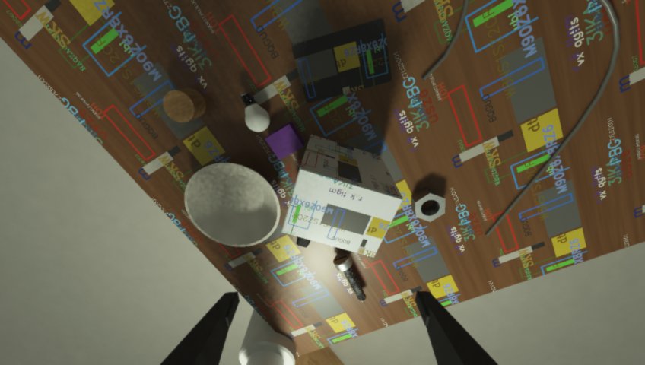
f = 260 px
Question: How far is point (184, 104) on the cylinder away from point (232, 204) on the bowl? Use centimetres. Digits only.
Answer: 12.2

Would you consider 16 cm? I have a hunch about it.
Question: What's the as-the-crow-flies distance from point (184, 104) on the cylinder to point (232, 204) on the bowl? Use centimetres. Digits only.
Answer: 12.2

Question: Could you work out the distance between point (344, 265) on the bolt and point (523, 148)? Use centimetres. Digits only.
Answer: 23.4

